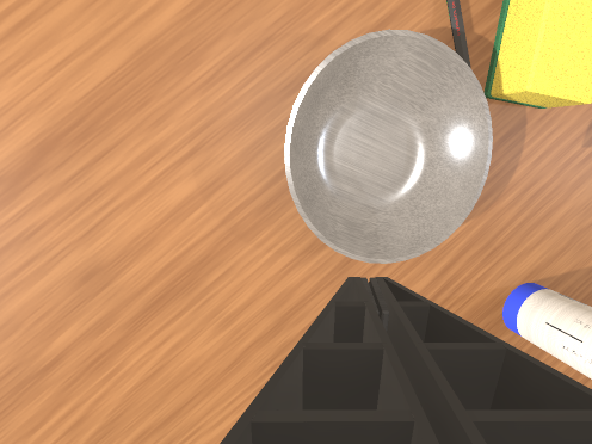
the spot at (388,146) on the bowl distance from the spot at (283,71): 87 millimeters.
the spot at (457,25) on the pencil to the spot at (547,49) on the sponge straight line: 57 millimeters.
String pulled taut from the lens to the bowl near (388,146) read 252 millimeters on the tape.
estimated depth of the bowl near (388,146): 252 millimeters.
